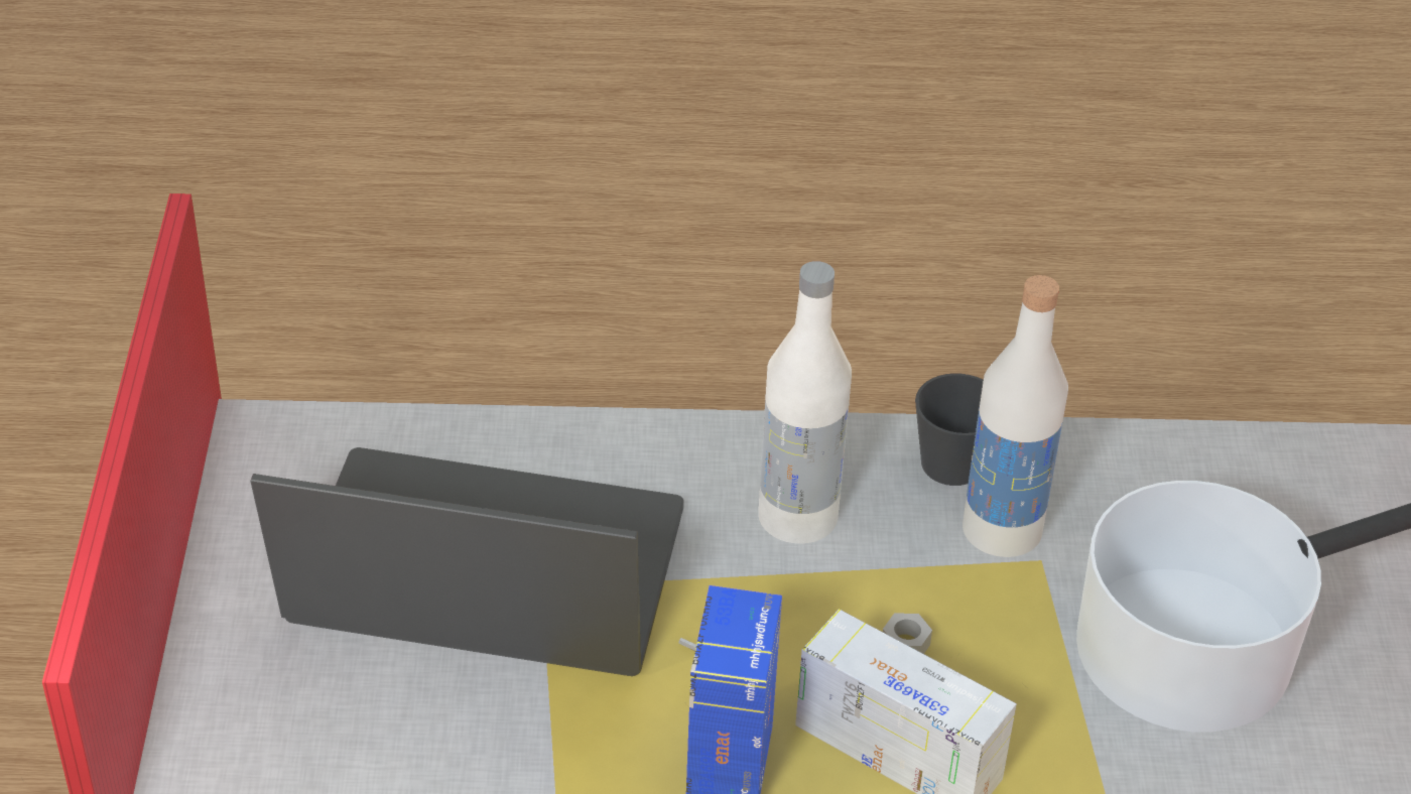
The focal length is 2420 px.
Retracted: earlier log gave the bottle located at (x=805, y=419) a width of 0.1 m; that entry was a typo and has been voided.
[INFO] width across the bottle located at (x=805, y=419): 0.07 m.
